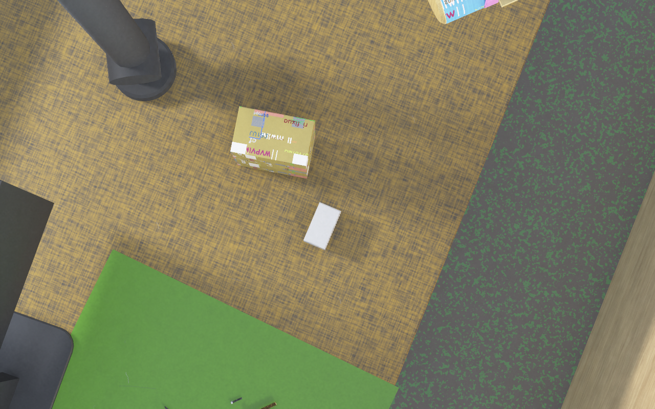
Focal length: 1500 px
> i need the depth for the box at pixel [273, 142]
1.9 metres
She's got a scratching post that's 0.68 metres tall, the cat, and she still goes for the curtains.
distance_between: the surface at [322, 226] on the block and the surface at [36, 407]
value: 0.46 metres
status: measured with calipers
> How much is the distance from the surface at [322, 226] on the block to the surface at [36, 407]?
0.46 metres
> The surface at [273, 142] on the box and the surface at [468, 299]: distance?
0.95 metres
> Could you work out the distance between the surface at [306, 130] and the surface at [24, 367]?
0.52 metres
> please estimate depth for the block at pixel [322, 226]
2.03 metres
